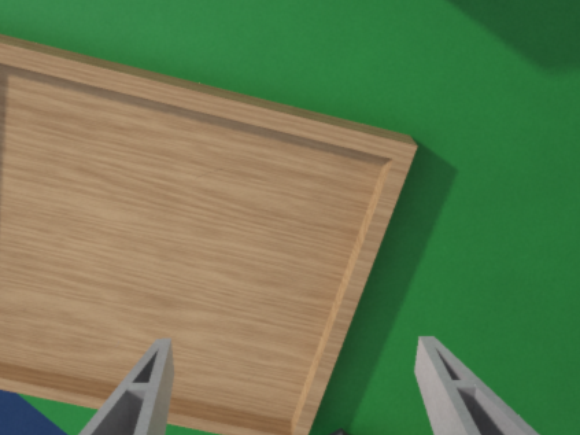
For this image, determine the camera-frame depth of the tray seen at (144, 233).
9.3 inches.
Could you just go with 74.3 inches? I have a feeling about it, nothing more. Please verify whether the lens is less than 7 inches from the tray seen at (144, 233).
No.
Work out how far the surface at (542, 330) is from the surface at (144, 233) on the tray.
7 inches.
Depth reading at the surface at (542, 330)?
10.4 inches.
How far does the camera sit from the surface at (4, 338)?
10.1 inches.
